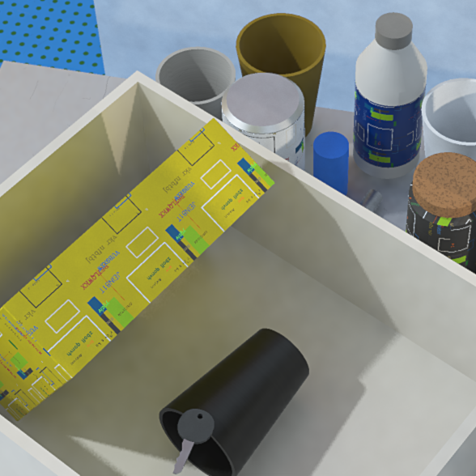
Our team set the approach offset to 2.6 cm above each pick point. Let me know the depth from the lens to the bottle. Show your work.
Actual size ≈ 5.8 cm
Edges: (354, 94), (424, 96)
Size in pixels = √((424 − 354)² + (96 − 94)²) = 70 px
Focal length ≈ 1440 px
Depth = focal length × actual size / size in pixels = 1440 × 5.8 / 70 = 119.3 cm
